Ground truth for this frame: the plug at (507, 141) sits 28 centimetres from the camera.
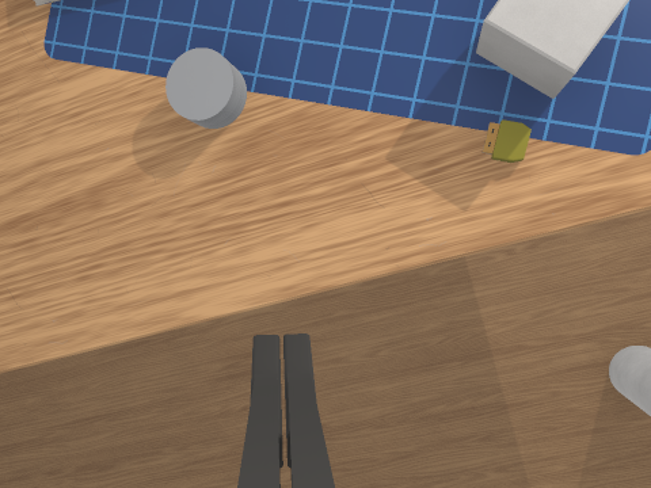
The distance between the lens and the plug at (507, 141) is 28 centimetres.
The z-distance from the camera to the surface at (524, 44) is 24 centimetres.
